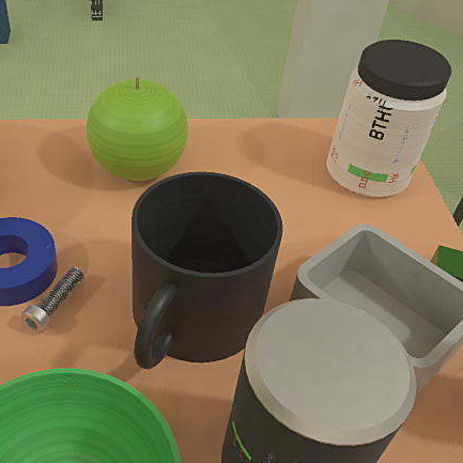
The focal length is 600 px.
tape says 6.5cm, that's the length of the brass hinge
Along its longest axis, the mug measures 12cm.
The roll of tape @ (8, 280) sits 40.2cm from the camera.
